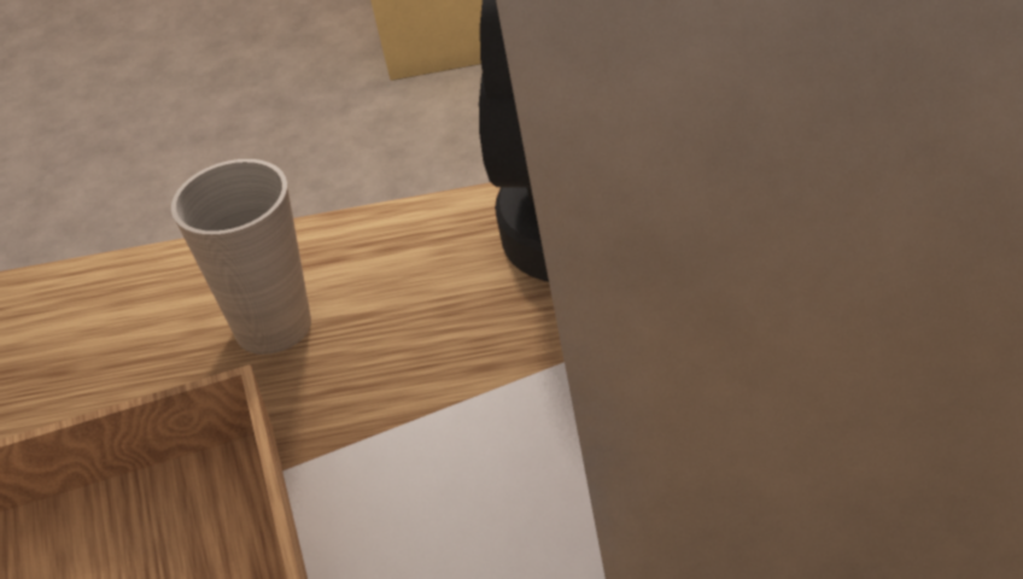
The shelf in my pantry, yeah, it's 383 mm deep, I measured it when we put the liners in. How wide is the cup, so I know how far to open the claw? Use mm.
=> 63 mm
